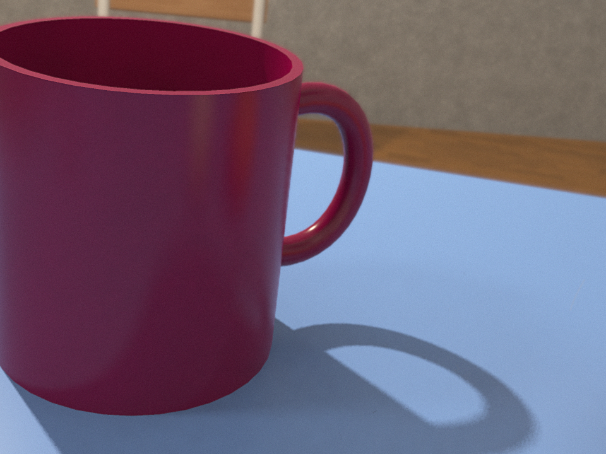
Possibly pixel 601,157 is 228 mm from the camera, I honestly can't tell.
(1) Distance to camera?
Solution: 3279 mm
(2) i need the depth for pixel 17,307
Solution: 214 mm
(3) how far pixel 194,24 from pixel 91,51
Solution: 33 mm
